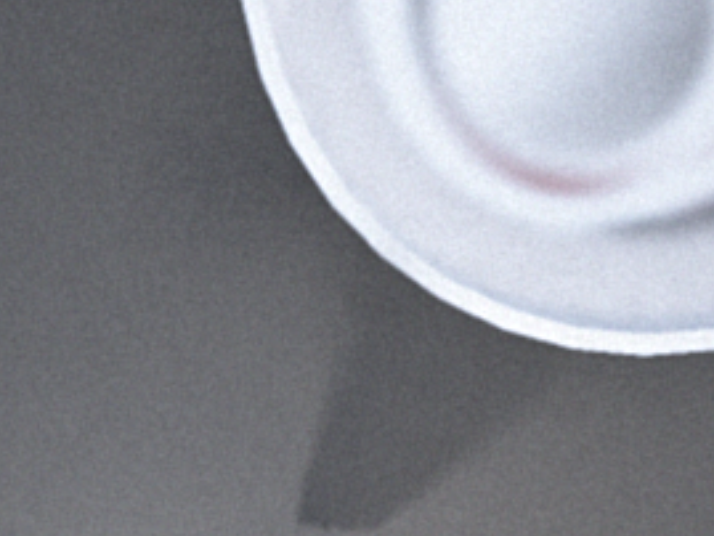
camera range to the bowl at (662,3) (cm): 16.5
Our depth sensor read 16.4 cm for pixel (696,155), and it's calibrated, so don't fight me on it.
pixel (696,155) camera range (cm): 16.4
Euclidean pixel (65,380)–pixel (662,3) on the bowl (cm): 14
